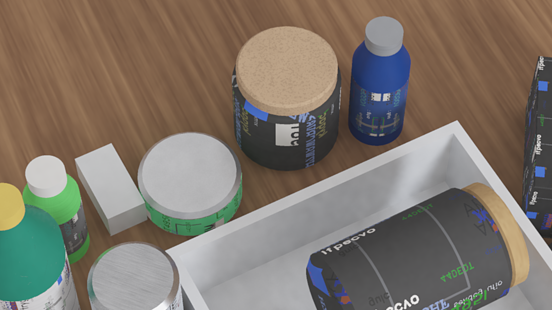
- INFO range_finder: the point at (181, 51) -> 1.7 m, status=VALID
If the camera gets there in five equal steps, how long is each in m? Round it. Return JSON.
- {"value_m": 0.34}
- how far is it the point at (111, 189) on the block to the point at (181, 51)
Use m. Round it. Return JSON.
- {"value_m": 0.22}
